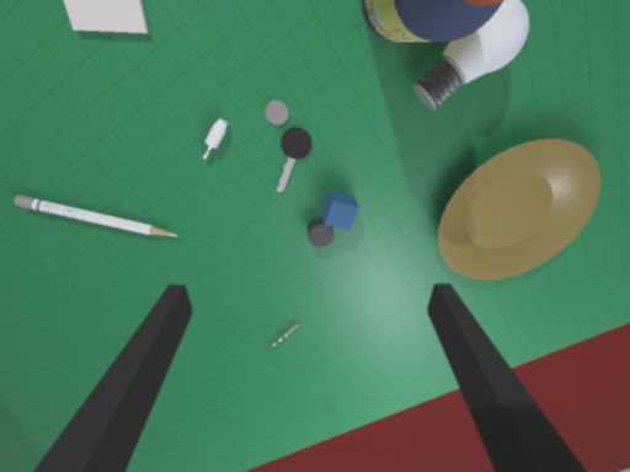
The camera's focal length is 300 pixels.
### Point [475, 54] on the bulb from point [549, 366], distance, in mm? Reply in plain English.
~2282 millimeters

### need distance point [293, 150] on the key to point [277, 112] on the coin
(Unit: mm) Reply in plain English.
roughly 33 millimeters

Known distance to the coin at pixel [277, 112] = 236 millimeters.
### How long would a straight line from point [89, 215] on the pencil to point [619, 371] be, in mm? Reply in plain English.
It comes to 2776 millimeters.

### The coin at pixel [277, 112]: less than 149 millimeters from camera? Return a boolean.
false

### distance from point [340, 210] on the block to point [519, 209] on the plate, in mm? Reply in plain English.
It comes to 186 millimeters.

